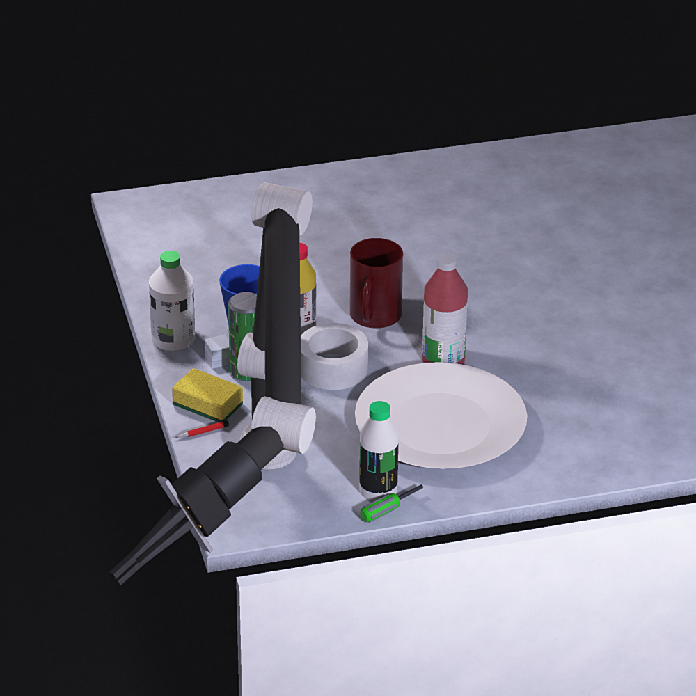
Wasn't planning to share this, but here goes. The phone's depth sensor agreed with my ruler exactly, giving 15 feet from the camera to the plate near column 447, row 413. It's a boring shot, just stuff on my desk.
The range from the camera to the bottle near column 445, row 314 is 15 feet.
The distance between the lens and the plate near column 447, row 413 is 15 feet.
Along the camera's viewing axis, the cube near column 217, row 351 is 15 feet out.
